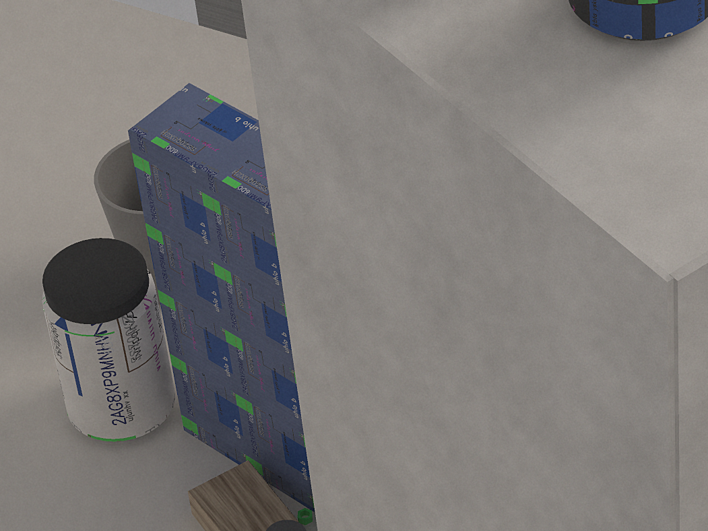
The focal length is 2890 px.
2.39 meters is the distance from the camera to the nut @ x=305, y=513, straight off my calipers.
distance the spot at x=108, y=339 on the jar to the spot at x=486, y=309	0.69 meters
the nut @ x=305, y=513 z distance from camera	2.39 meters
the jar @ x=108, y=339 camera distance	2.37 meters
